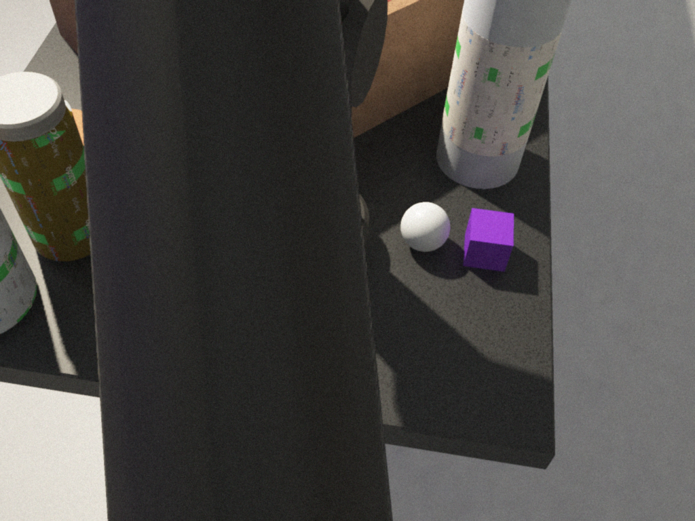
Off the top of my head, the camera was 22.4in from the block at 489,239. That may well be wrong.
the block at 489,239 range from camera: 22.6in
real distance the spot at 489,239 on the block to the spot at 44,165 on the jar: 12.9in
